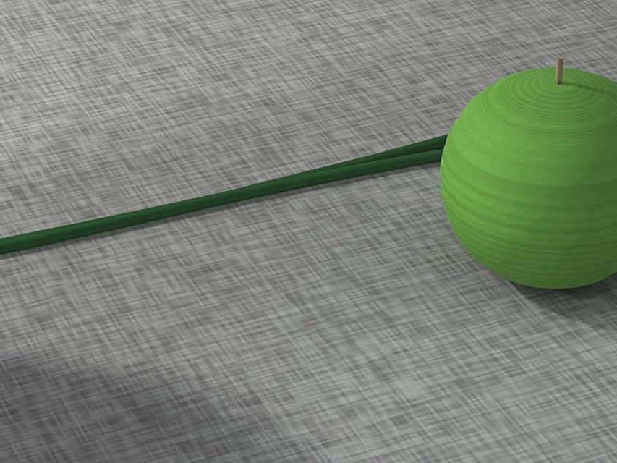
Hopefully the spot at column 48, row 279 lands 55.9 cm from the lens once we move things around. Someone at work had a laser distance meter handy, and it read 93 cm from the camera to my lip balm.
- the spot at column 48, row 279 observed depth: 81.6 cm
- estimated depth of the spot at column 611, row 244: 76.9 cm
